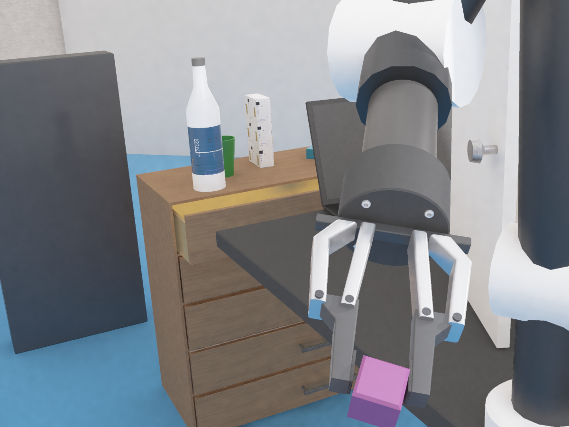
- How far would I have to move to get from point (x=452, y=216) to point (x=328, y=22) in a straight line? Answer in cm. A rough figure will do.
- 334 centimeters
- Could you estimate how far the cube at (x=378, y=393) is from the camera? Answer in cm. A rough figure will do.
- 31 centimeters
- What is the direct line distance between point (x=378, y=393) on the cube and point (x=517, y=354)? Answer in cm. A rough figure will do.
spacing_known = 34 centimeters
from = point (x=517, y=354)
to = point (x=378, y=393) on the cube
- 34 centimeters
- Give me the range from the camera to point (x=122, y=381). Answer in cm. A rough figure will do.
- 204 centimeters
